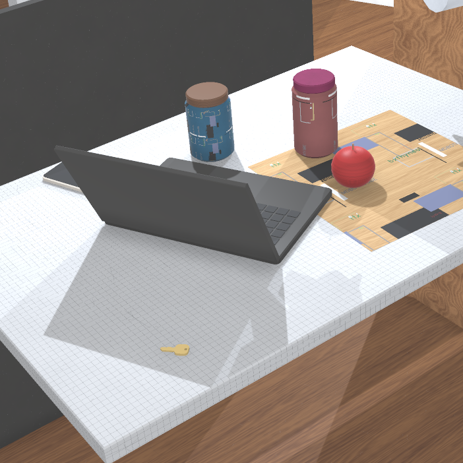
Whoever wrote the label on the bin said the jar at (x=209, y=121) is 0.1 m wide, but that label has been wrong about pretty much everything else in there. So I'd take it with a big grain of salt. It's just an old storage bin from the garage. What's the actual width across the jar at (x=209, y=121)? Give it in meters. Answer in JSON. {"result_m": 0.07}
